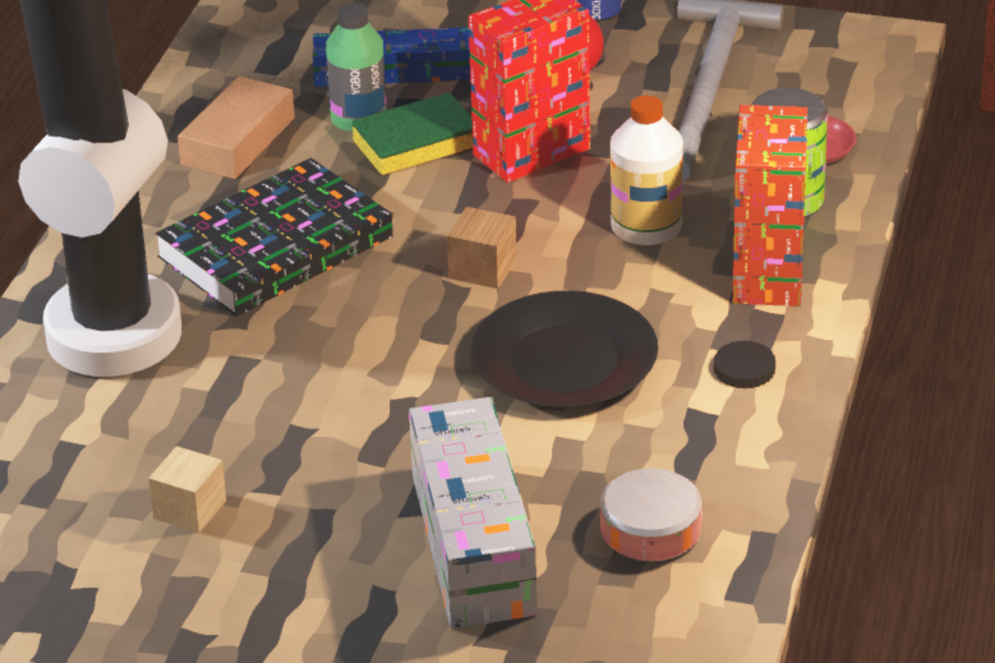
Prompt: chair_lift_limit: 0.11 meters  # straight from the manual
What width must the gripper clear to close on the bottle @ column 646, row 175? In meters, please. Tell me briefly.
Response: The bottle @ column 646, row 175: about 0.07 meters.

